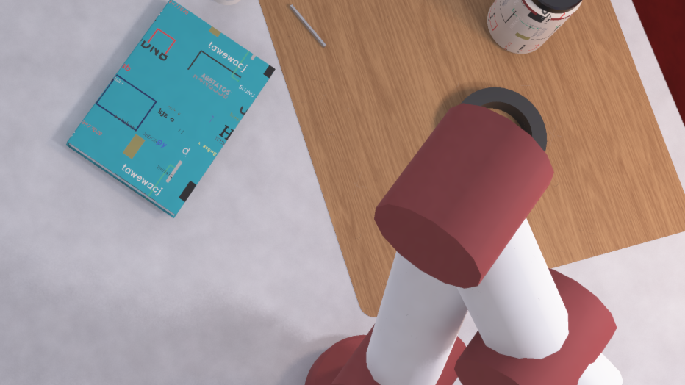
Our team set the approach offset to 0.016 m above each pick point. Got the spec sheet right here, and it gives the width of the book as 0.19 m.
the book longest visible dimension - 0.28 m.
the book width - 0.19 m.
